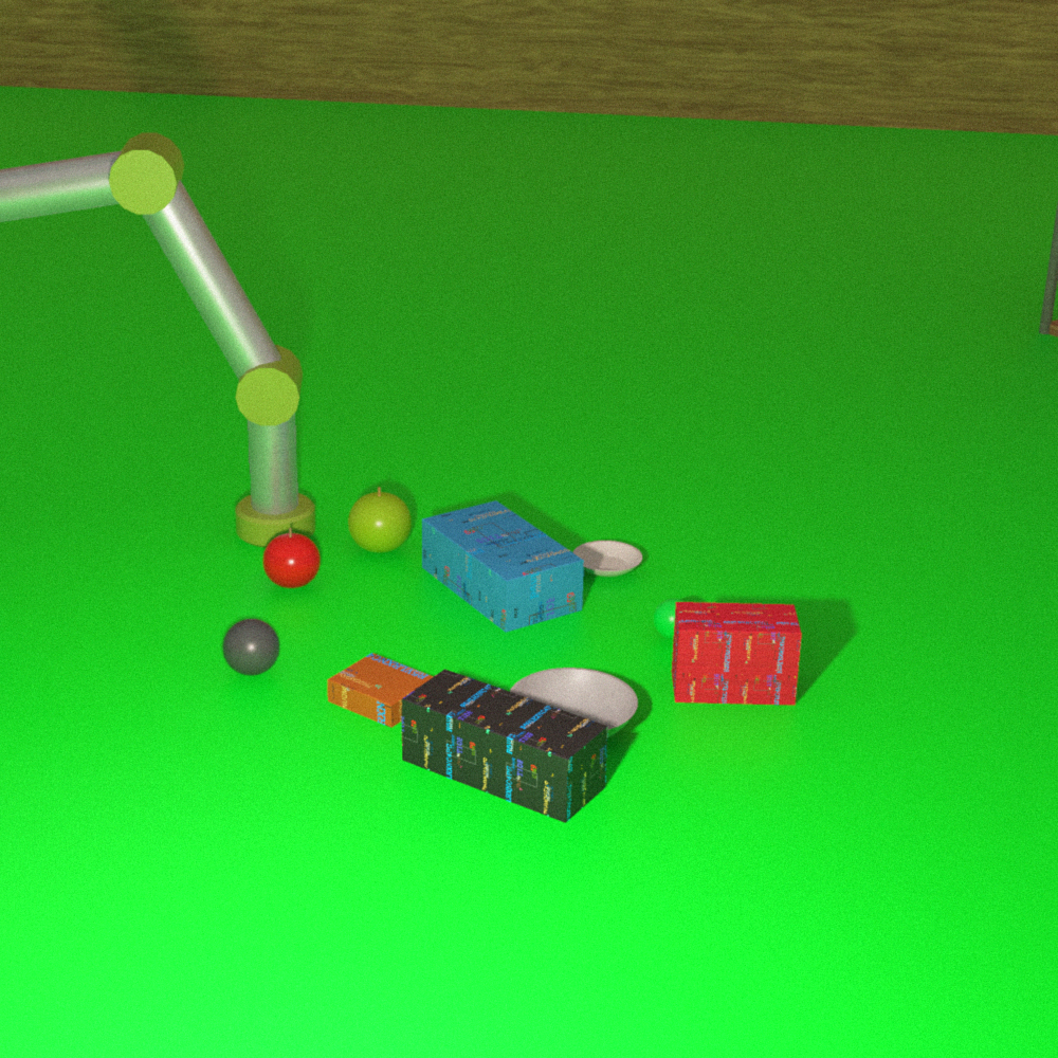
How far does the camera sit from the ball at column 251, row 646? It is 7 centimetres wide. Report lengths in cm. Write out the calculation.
Physical size = 7.0 cm, as given
Opposite edges: (222, 647), (278, 647)
Size in pixels = 278 - 222 = 56 px
Focal length: about 1850 px
Depth = focal length * physical size / size in pixels = 1850 * 7.0 / 56 = 231.2 cm
